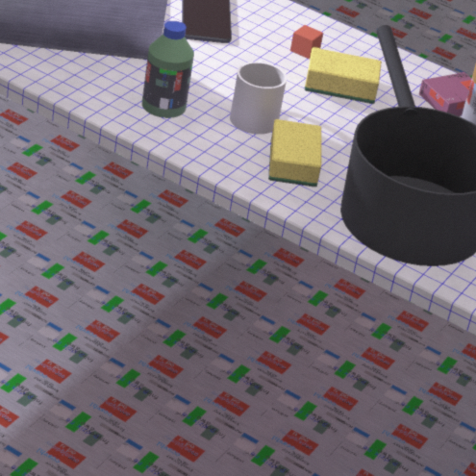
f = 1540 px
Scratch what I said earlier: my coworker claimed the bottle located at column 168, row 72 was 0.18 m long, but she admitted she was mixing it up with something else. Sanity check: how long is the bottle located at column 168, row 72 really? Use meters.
0.14
